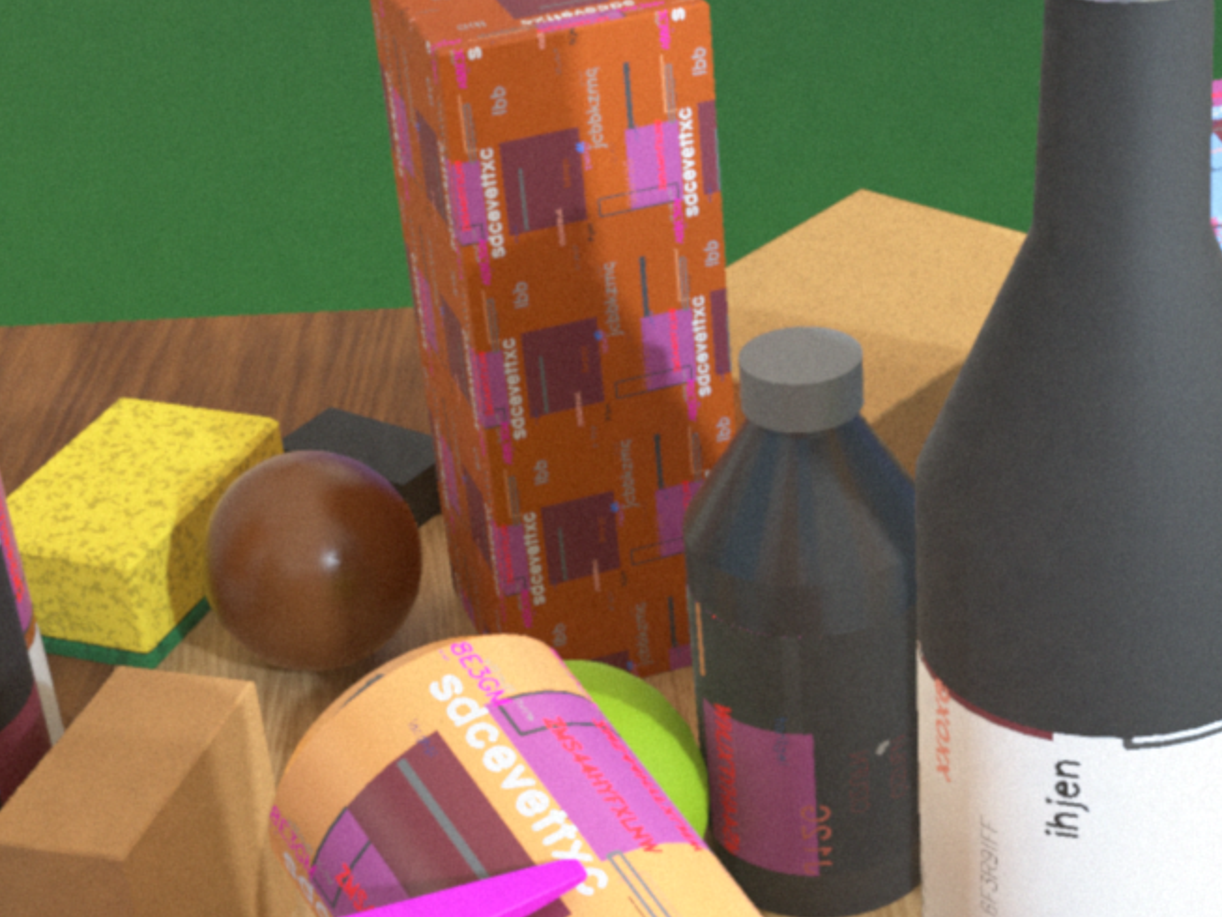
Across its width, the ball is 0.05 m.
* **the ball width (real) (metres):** 0.05
